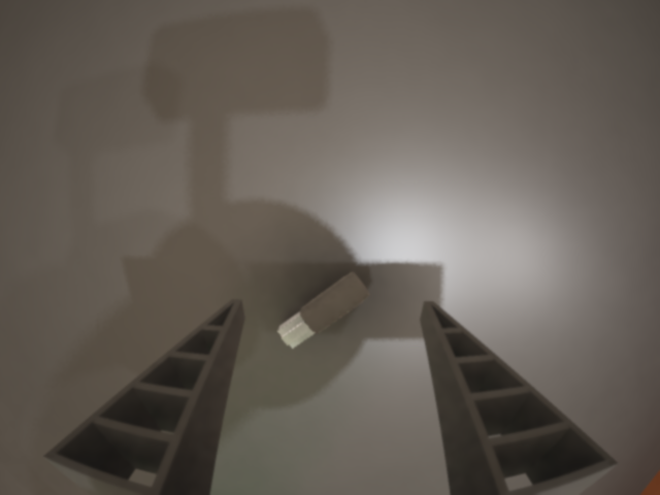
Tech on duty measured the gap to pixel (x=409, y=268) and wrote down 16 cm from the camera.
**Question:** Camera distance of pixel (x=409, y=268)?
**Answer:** 16 cm

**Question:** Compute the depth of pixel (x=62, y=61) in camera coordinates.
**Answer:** 14.3 cm

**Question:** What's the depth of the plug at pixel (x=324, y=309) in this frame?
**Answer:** 15.2 cm

